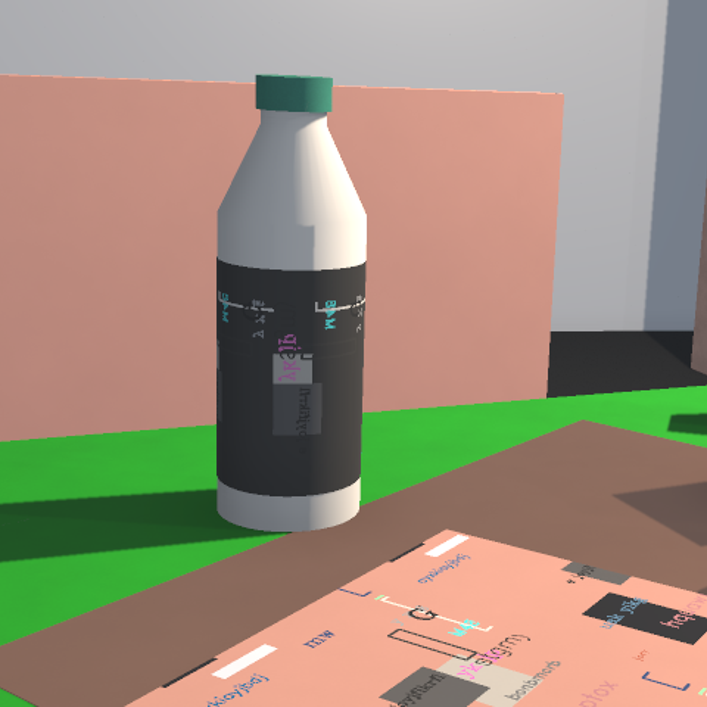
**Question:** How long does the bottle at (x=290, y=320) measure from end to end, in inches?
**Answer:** 7.1 inches

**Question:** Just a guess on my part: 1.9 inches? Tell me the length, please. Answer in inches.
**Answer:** 7.1 inches

